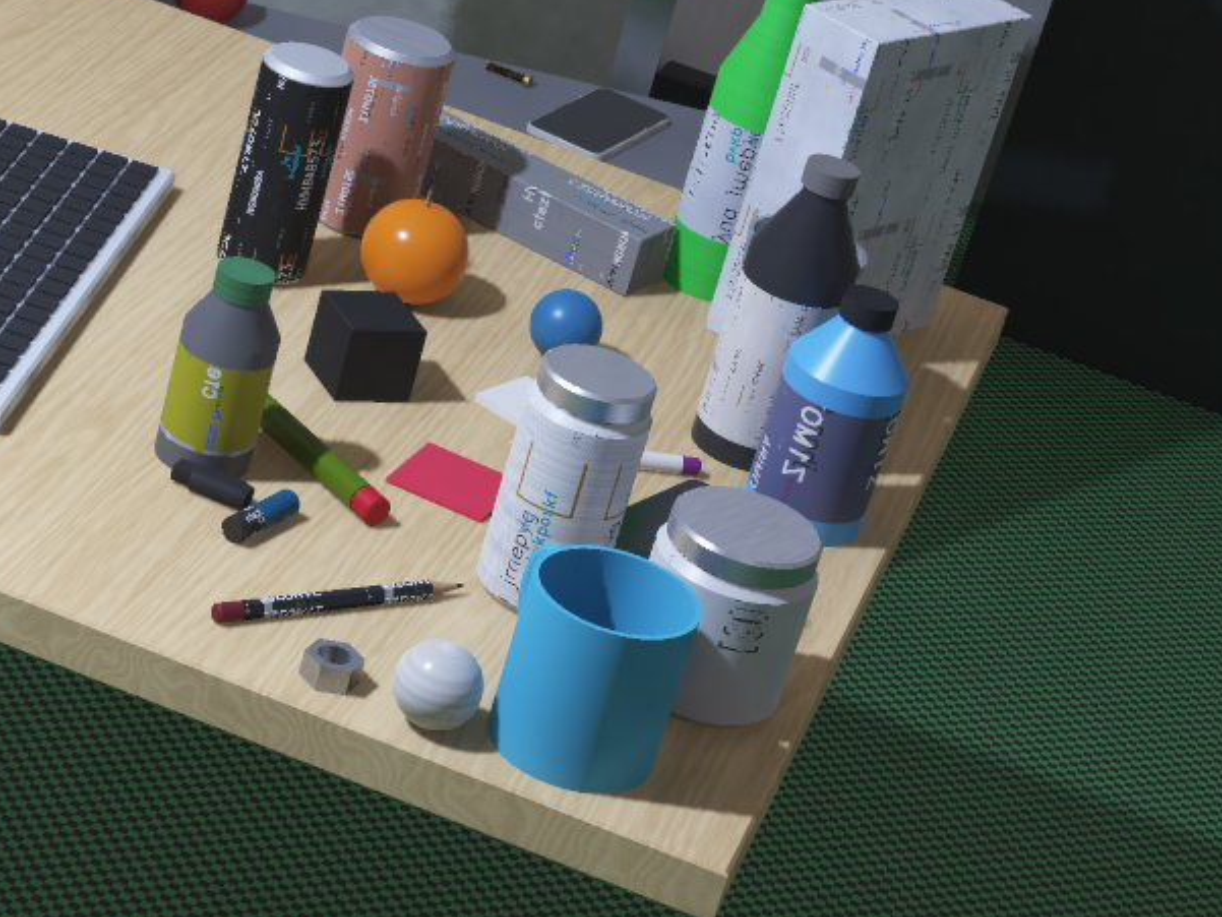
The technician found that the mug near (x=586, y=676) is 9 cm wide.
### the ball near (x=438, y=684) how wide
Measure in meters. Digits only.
0.05

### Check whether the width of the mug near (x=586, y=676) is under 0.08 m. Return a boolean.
False

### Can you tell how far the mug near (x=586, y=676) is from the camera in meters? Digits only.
1.84

